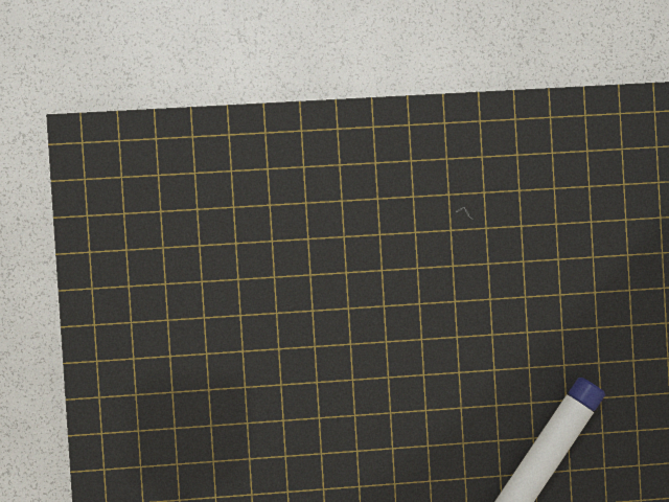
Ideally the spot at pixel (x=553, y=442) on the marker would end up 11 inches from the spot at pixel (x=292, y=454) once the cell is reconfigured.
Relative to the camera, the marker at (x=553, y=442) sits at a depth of 10 inches.
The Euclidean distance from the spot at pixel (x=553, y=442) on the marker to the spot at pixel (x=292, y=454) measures 4.4 inches.
